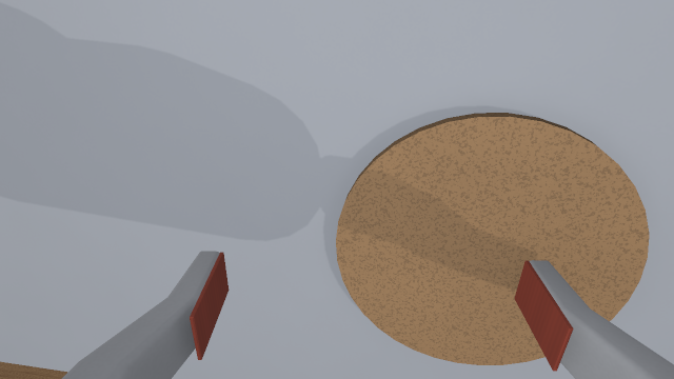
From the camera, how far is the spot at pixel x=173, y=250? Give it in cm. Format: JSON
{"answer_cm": 15.3}
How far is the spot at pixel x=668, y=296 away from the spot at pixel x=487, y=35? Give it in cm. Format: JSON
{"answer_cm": 9.7}
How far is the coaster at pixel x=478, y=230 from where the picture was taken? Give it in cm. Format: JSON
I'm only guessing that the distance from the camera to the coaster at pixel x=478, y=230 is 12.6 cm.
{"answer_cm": 12}
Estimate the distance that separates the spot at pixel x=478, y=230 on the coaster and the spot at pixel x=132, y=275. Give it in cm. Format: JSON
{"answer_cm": 13.5}
